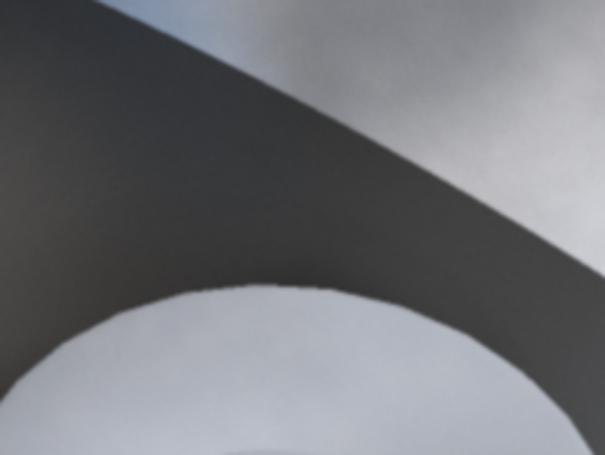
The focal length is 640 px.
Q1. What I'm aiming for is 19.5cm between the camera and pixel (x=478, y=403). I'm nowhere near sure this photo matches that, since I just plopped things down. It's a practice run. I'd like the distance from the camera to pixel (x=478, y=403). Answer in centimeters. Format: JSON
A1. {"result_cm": 16.1}

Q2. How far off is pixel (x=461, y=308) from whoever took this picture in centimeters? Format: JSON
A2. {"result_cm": 17.7}

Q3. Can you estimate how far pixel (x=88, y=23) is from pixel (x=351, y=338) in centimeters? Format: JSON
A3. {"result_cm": 12.6}

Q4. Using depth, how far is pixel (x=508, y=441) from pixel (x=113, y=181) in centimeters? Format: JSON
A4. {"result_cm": 13.5}

